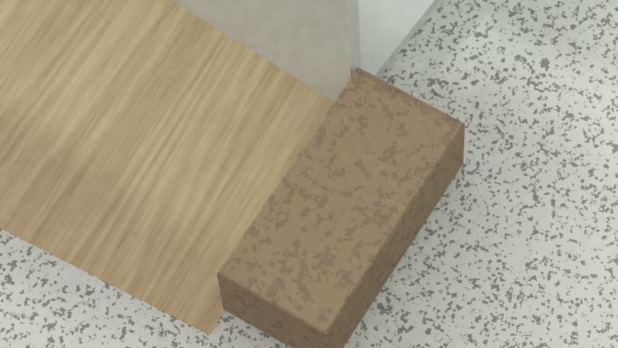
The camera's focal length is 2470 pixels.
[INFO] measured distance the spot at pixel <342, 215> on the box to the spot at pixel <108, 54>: 14 cm.
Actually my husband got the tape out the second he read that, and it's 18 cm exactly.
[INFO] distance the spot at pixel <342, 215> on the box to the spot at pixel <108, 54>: 18 cm.
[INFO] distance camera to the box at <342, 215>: 123 cm.
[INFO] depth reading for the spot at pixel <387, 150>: 124 cm.
